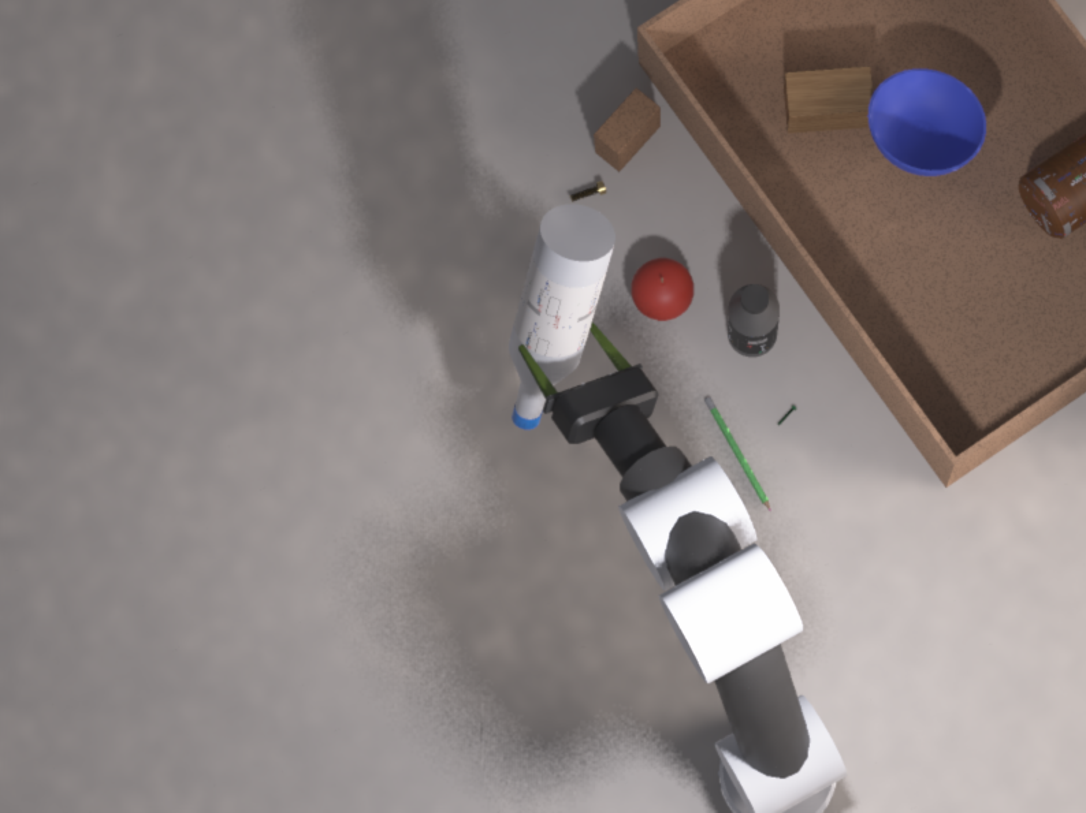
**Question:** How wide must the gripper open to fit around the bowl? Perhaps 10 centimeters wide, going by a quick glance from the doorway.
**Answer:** About 13 centimeters across.

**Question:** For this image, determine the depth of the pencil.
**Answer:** Roughly 360 centimeters from the viewpoint.

